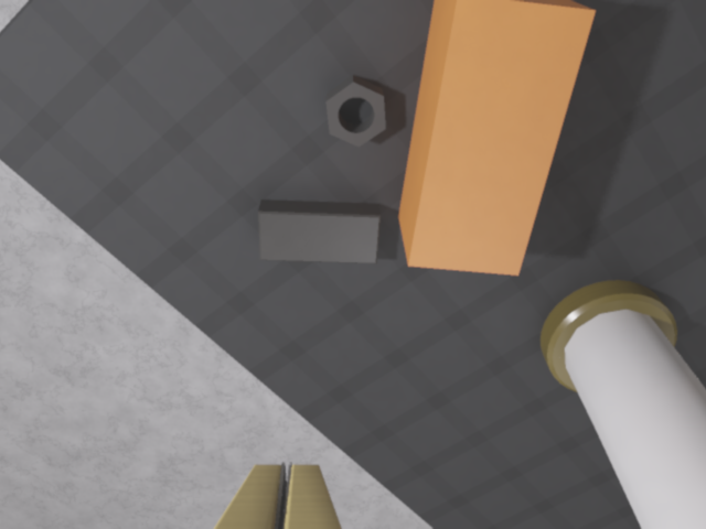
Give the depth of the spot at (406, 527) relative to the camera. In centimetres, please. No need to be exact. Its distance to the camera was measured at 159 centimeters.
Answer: 159 centimeters
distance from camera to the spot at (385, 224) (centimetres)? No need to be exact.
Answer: approximately 38 centimeters
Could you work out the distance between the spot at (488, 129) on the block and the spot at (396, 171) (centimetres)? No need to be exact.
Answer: approximately 8 centimeters
